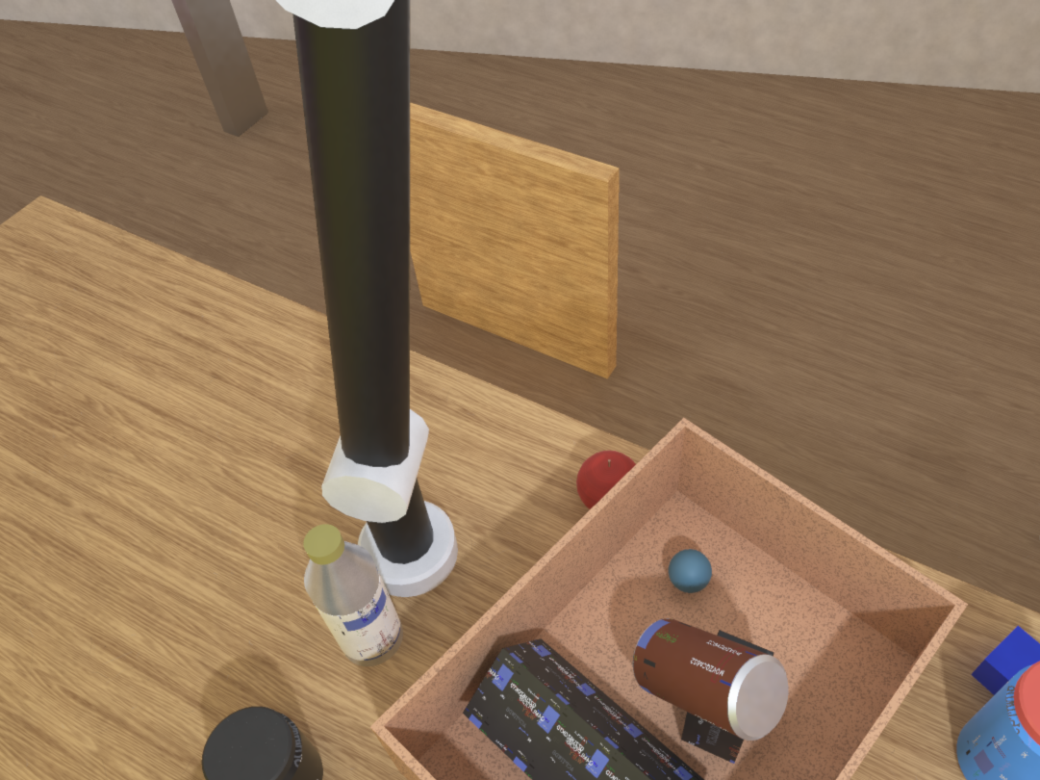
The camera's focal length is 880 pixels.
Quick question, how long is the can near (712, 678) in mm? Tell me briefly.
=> The true length of the can near (712, 678), not its pixel size, is 130 mm.
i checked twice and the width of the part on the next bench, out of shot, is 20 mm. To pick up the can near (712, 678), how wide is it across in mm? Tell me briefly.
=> The can near (712, 678) measures 63 mm across.
